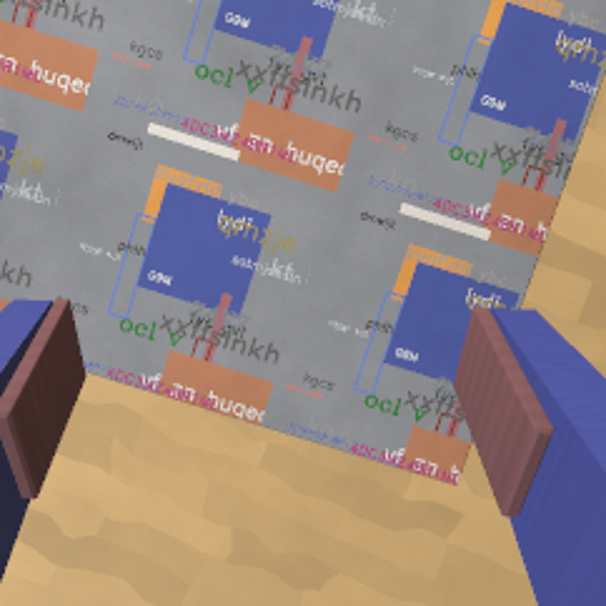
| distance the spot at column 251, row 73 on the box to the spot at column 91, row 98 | 6.3 cm |
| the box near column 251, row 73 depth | 21.5 cm |
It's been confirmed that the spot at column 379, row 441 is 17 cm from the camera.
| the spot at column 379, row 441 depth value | 17 cm |
